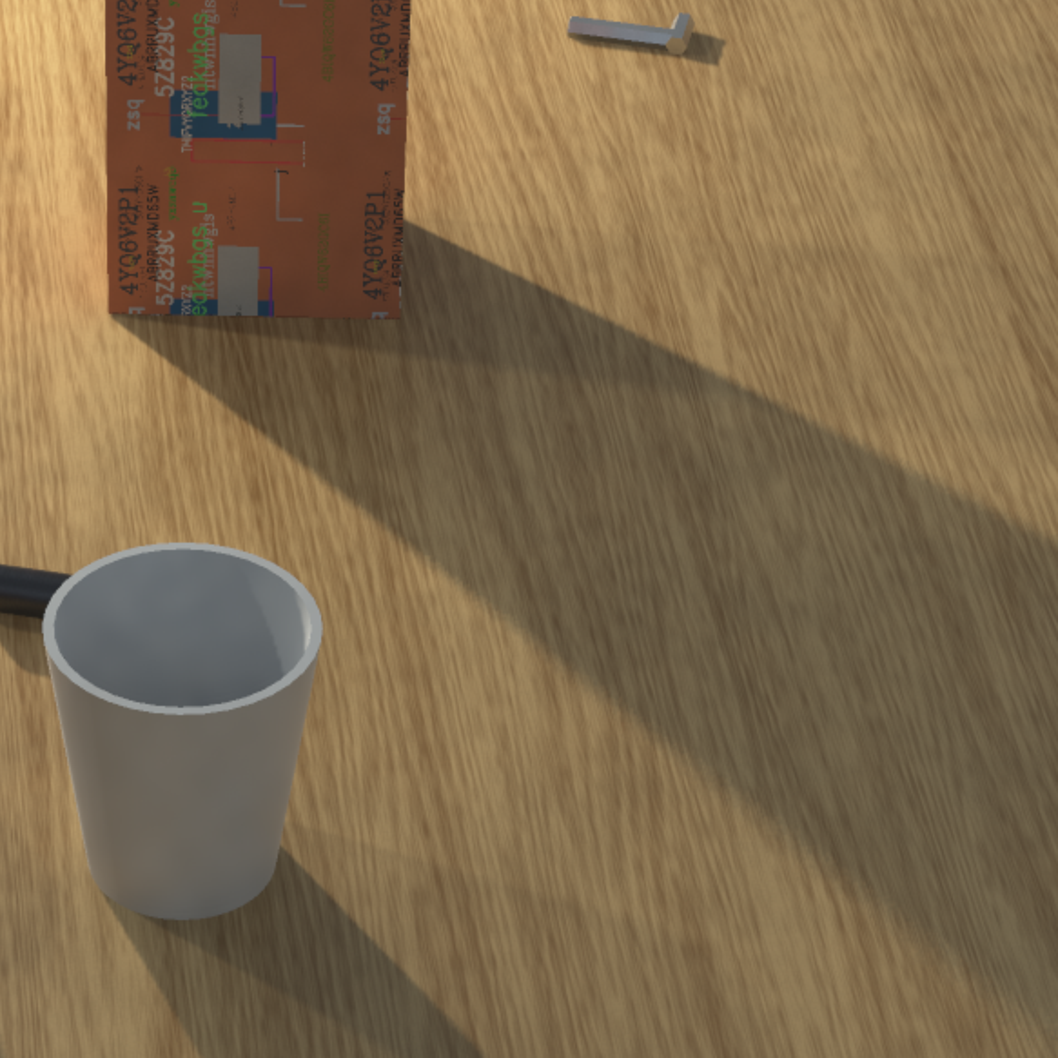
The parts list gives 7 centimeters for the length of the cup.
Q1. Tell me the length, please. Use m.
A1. 0.07 m

